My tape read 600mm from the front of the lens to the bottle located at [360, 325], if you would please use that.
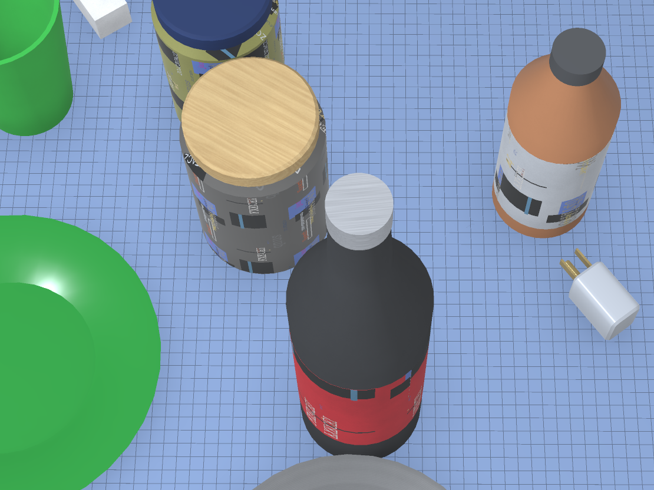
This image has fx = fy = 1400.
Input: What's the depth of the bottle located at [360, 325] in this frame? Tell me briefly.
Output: That's given as 600mm.
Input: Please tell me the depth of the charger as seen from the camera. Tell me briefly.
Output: Depth: 777mm.
